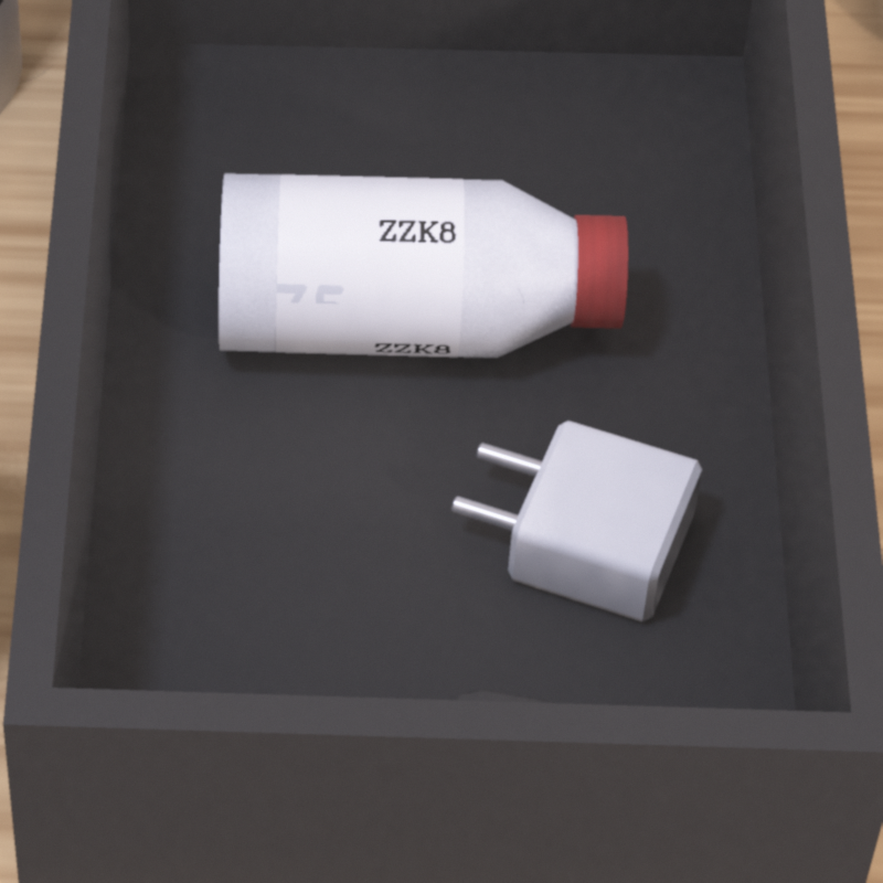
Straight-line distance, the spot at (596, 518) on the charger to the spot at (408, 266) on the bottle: 8.4 cm.
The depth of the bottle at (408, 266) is 88.4 cm.
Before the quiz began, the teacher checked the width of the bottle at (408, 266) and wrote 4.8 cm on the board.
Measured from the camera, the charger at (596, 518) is 87.9 cm away.
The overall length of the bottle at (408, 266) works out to 11 cm.
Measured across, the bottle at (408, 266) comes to 4.8 cm.
